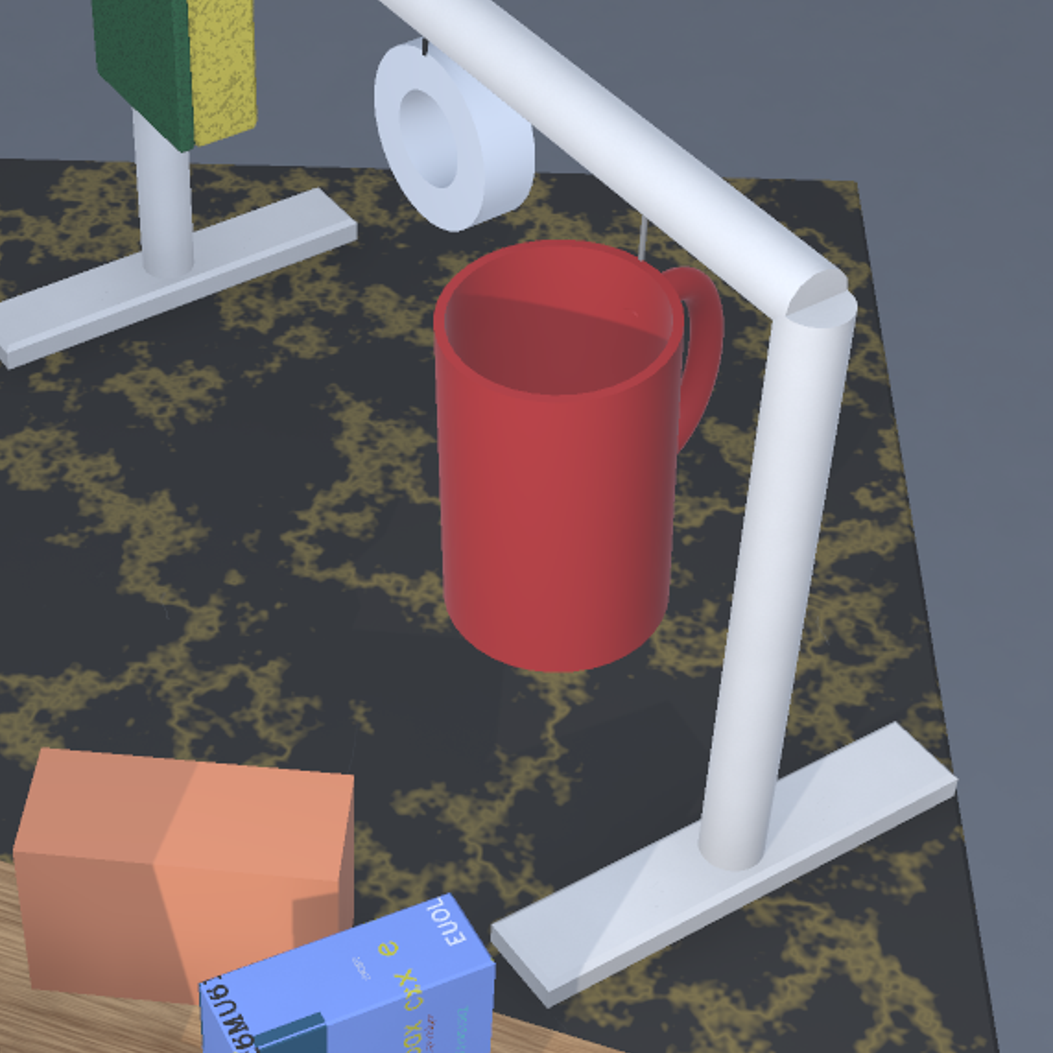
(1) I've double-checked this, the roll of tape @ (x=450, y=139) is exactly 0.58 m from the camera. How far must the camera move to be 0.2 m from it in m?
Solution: 0.38 m
